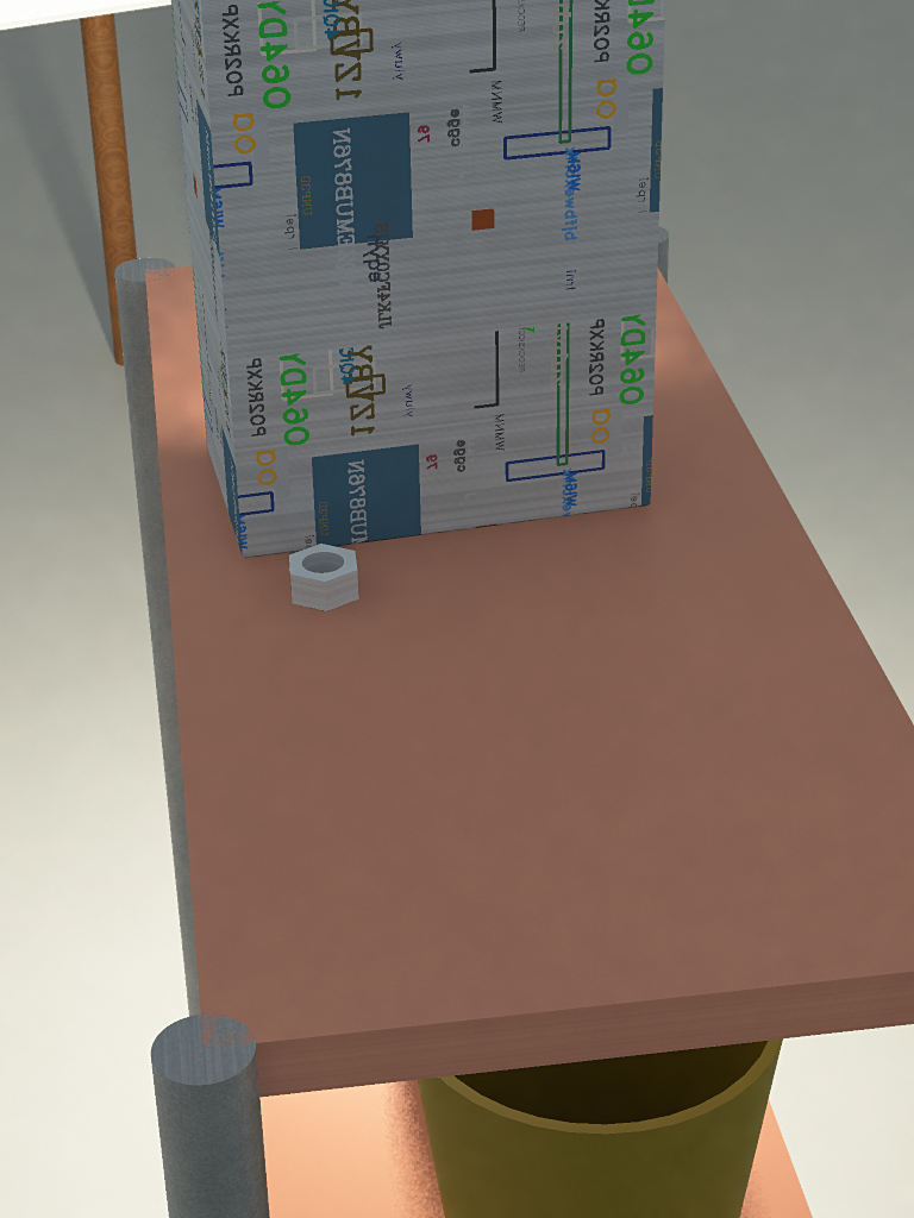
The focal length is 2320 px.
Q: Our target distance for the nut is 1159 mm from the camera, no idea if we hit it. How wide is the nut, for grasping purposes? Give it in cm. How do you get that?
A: Distance ≈ 55.6 cm
Edge pixels: (290, 579), (357, 575)
Size in the image = √((357 − 290)² + (579 − 575)²) = 67 px
True size = distance × size in the image / focal length = 55.6 × 67 / 2320 = 1.6 cm
